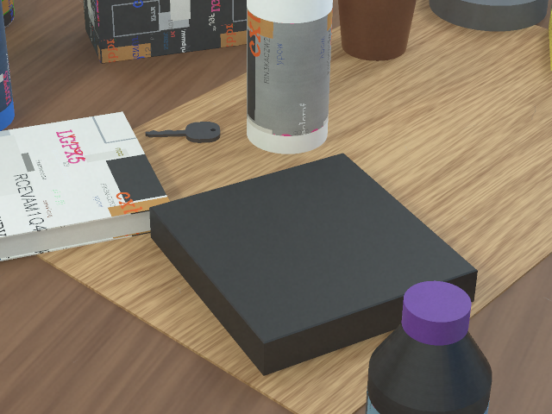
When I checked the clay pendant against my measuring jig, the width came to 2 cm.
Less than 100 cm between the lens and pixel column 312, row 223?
Yes
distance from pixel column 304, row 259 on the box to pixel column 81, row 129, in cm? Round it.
Looks like 23 cm.
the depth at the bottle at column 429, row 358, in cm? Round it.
The camera is 56 cm from the bottle at column 429, row 358.
